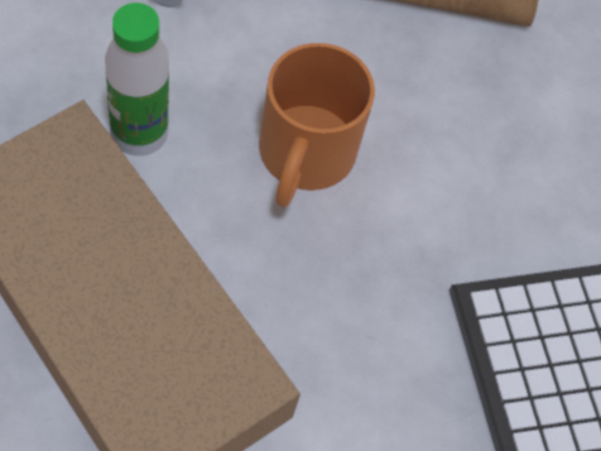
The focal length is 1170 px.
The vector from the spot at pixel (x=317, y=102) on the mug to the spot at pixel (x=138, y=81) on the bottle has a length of 16.1cm.
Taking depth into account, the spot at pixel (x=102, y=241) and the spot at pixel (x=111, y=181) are 4.5cm apart.
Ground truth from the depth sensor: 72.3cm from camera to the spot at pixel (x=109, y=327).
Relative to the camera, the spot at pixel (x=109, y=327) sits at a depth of 72.3cm.
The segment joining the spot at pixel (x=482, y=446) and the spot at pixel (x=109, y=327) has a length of 24.8cm.
